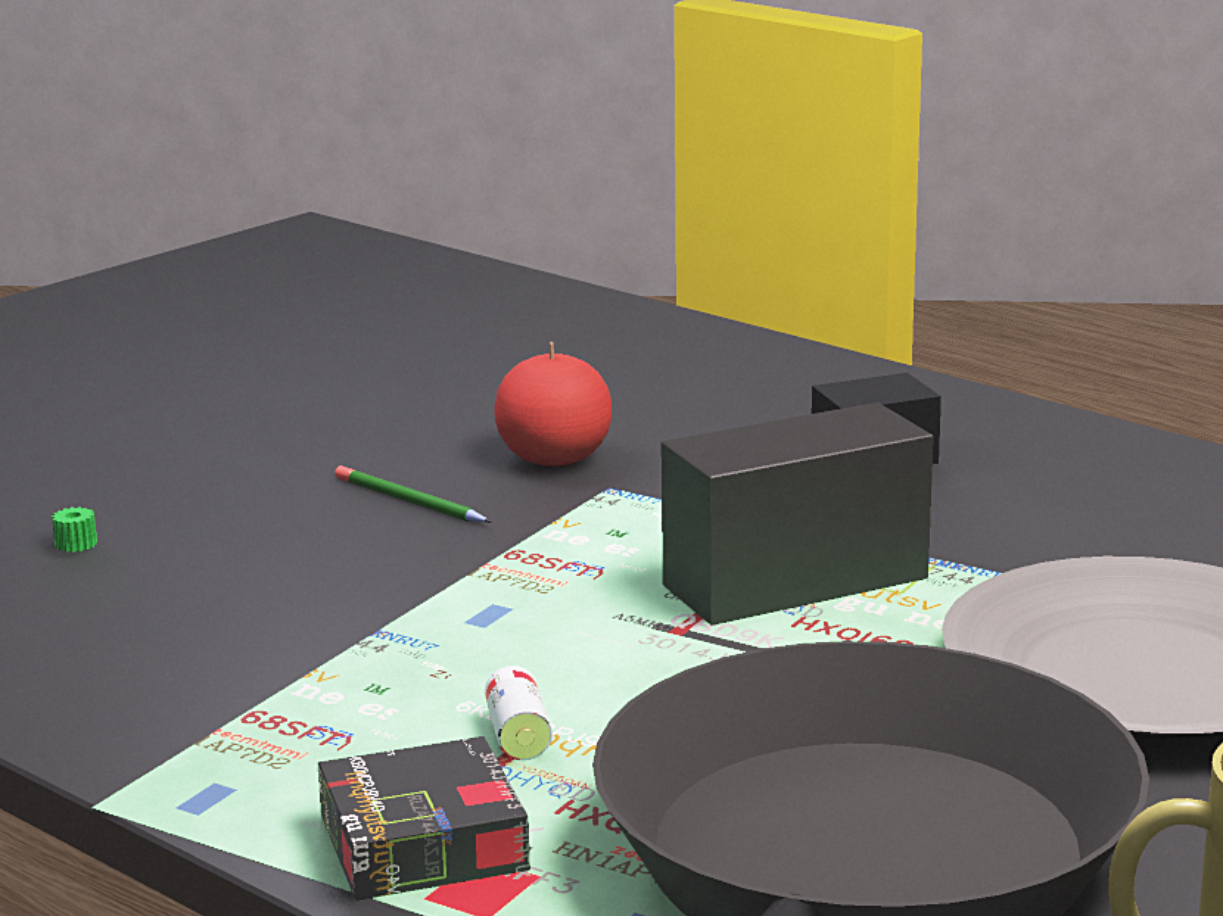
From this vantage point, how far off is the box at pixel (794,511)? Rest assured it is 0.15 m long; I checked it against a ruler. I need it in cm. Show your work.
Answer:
Physical size = 15.0 cm (from the question)
Edge pixels: (662, 537), (930, 489)
Size in pixels = √((930 - 662)² + (537 - 489)²) = 272 px
Focal length ≈ 2480 px
Distance from the camera = focal length · physical size / size in pixels = 2480 · 15.0 / 272 = 136.8 cm
